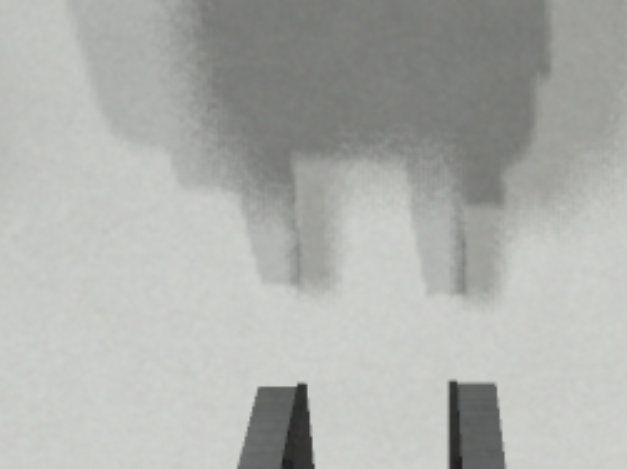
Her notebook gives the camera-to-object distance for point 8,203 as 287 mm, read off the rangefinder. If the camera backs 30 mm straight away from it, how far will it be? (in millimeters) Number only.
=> 317
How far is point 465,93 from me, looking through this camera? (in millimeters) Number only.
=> 260
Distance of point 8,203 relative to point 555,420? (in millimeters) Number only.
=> 172
